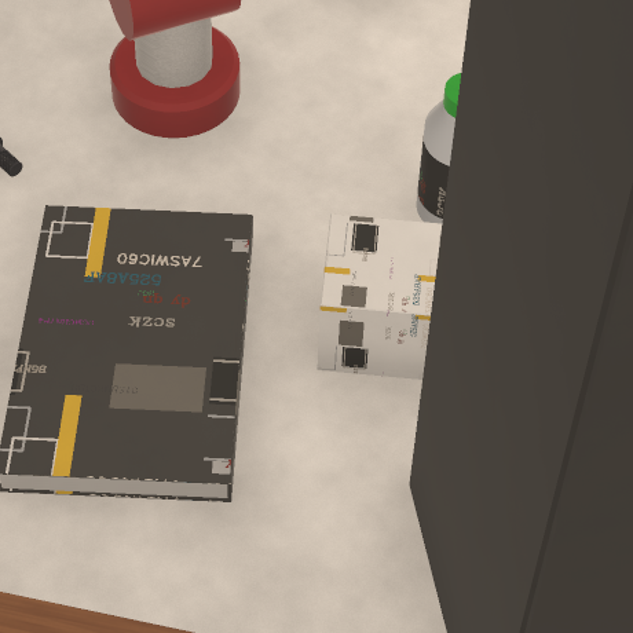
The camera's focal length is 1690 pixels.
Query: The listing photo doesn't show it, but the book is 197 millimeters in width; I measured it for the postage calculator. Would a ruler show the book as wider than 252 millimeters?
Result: No
